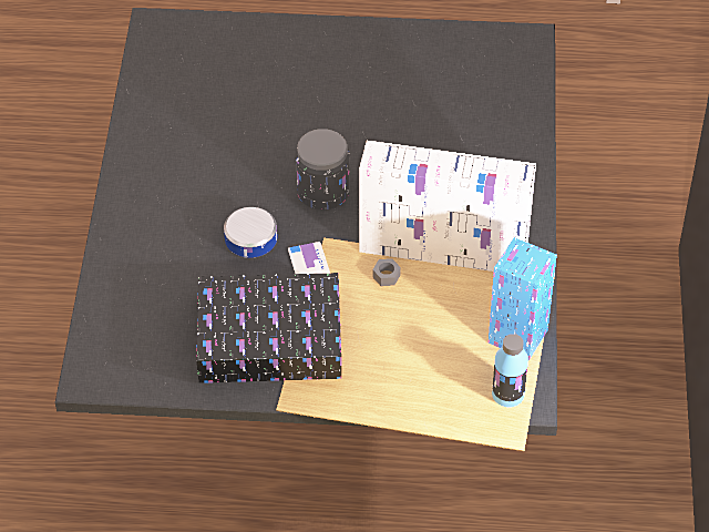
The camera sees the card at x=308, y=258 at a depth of 3.07 m.
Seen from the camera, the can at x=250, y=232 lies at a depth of 3.07 m.
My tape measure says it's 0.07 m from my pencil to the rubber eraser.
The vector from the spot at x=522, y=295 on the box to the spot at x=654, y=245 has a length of 1.13 m.
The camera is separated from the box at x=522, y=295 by 2.83 m.
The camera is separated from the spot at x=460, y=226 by 2.98 m.
